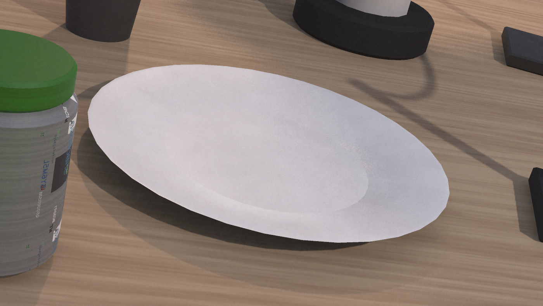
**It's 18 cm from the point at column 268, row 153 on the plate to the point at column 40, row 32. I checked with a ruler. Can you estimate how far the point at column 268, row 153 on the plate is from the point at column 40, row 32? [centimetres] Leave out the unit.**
18

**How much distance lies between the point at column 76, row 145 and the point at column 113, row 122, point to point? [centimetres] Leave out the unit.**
2.1

